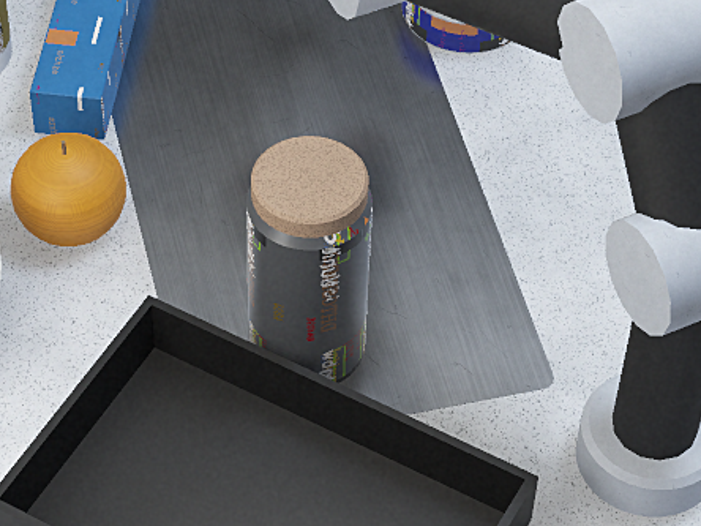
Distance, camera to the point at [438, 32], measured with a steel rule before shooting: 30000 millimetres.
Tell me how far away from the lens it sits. 30000 millimetres can't be right. It looks like about 1423 millimetres.
